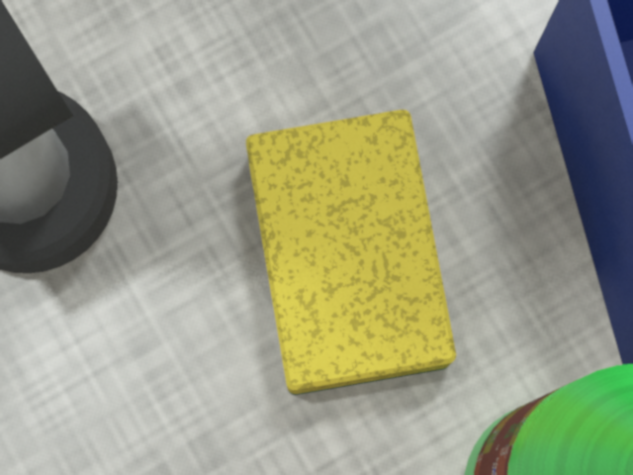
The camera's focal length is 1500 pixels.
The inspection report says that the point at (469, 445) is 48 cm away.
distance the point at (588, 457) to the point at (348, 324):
15 cm.
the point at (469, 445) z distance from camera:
48 cm.
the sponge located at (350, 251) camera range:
47 cm.
